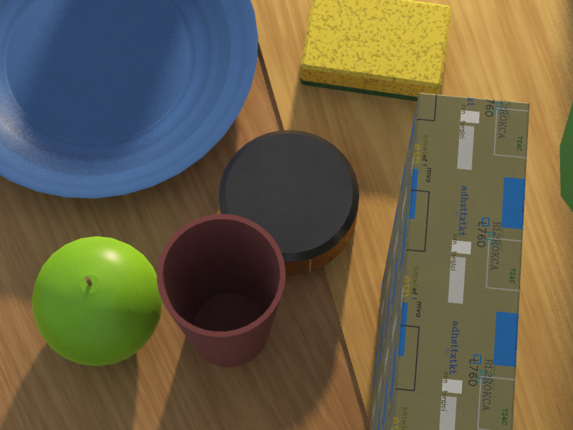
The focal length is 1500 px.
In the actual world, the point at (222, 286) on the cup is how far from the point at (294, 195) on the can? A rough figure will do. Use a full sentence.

The vector from the point at (222, 286) on the cup to the point at (294, 195) on the can has a length of 7 cm.

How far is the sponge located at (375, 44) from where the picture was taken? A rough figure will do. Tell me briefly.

The depth of the sponge located at (375, 44) is 94 cm.

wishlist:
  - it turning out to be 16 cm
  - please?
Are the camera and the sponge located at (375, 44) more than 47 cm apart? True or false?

true

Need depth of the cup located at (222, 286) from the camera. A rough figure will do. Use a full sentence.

The distance from the camera to the cup located at (222, 286) is 91 cm.

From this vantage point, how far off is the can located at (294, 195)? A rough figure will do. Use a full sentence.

The camera sees the can located at (294, 195) at a depth of 90 cm.

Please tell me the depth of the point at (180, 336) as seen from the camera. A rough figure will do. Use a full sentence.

The distance from the camera to the point at (180, 336) is 91 cm.

